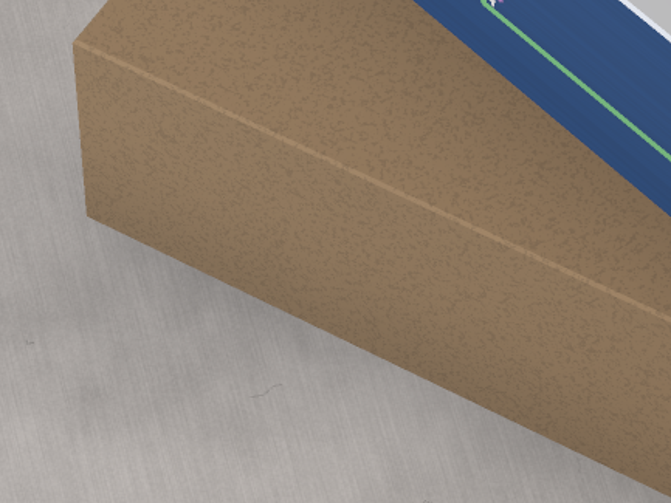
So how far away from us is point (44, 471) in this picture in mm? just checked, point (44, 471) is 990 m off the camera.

It looks closer to 989 millimeters, so I'd double-check that 990 m.

